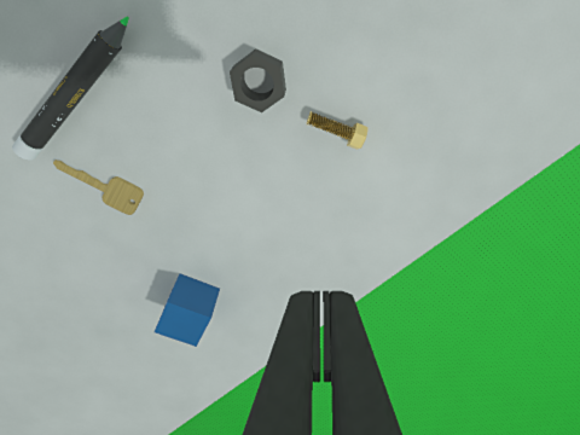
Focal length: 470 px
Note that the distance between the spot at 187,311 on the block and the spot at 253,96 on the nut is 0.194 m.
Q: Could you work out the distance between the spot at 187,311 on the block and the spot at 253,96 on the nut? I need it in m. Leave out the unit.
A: 0.194
